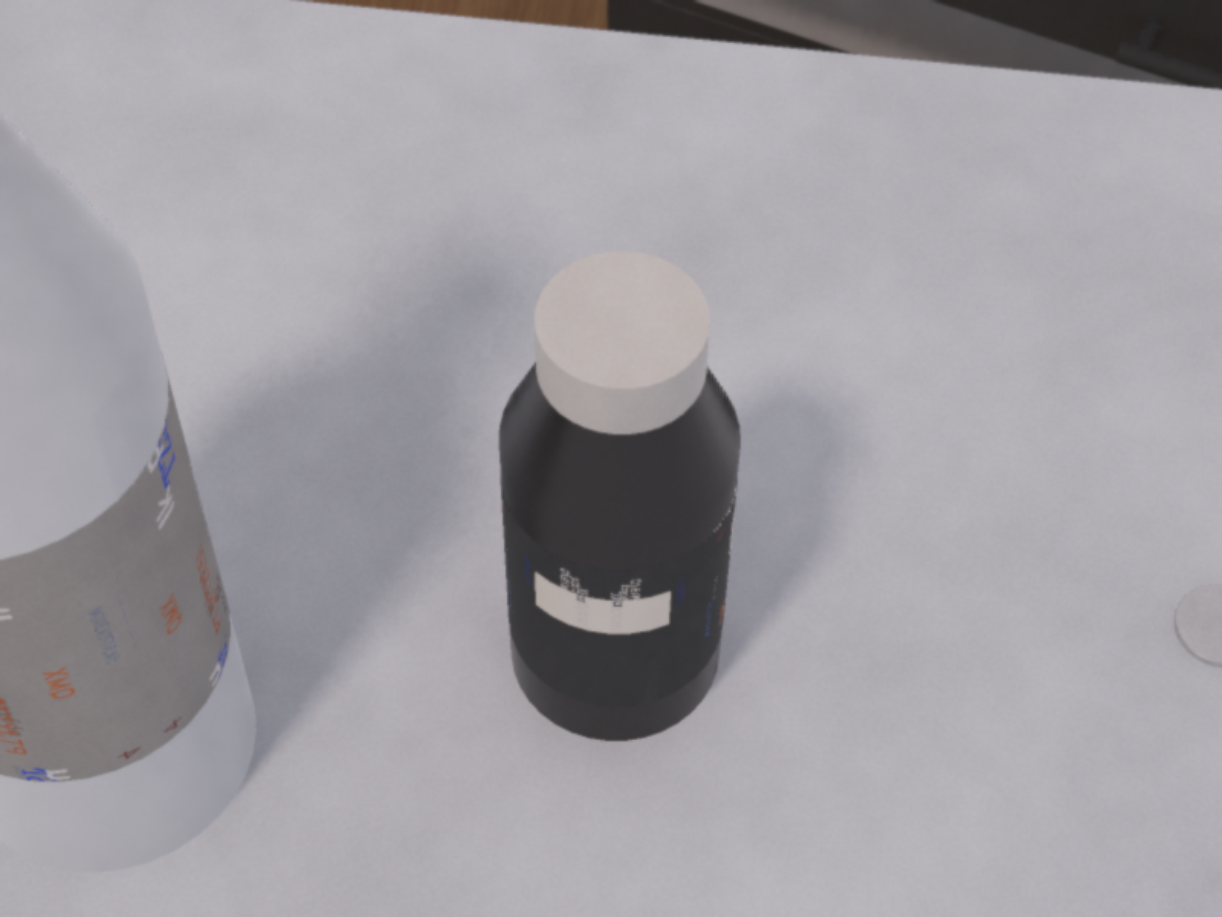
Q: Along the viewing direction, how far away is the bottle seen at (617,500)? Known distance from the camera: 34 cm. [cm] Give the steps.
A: Depth ≈ 34.0 cm (your figure)
There's nothing to calculate: the depth is 34.0 cm.
